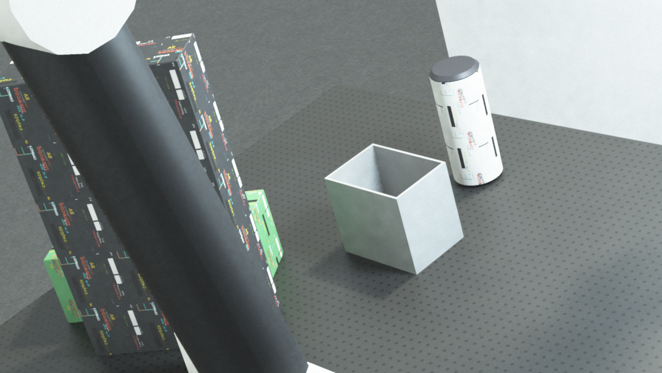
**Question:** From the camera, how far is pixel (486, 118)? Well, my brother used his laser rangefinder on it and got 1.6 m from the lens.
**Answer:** 1.6 m

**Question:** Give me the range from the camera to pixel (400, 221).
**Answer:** ~1.49 m

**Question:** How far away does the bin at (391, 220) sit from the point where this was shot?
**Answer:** ~1.5 m

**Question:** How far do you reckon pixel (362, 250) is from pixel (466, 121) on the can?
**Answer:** ~0.17 m

